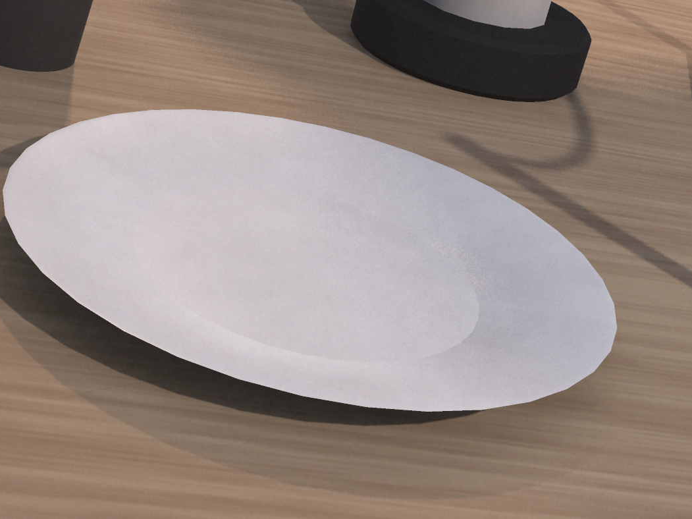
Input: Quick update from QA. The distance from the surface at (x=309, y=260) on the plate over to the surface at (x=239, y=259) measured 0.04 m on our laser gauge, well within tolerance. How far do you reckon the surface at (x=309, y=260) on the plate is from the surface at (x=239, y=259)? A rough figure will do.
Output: 0.04 m, going by the figure you gave.
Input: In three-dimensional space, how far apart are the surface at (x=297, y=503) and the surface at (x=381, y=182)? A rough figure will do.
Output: Straight line: 0.32 m.
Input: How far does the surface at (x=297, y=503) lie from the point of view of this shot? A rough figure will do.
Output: Depth: 0.61 m.
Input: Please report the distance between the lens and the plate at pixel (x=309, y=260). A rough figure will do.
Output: That's 0.8 m.
